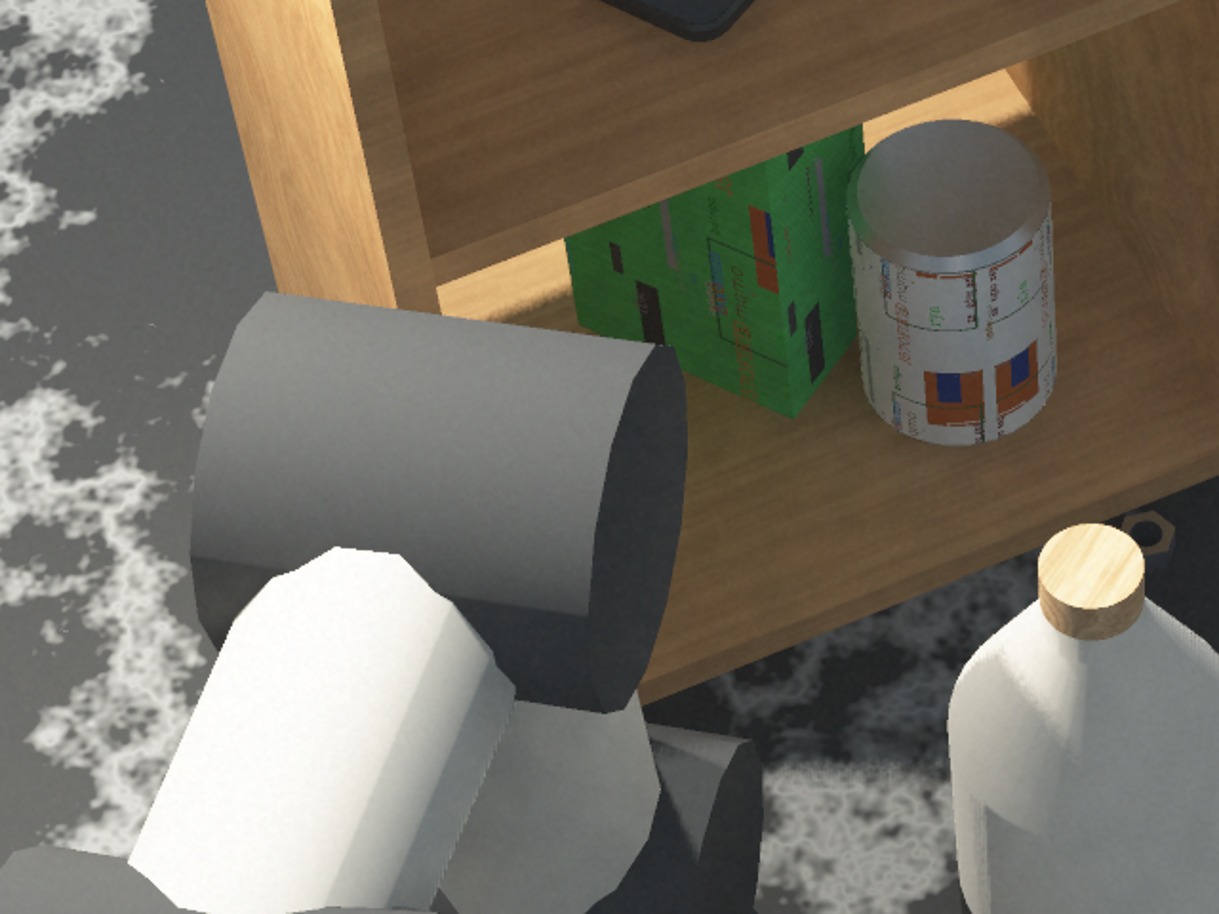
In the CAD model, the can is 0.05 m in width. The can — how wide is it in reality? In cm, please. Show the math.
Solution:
Real size = 5.0 cm (given)
There's nothing to calculate: the width is 5.0 cm.
